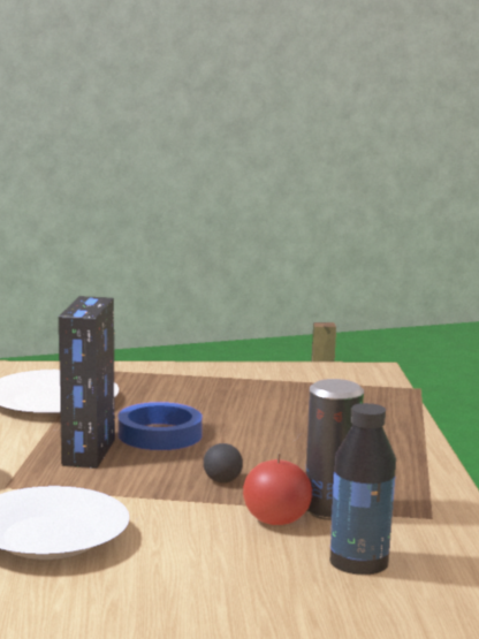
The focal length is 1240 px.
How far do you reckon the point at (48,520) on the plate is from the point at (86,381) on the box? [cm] 17.9 cm
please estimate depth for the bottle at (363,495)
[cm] 109.8 cm
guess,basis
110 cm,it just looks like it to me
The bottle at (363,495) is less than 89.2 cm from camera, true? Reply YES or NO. NO
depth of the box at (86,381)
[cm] 132 cm
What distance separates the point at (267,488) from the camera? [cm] 118.8 cm
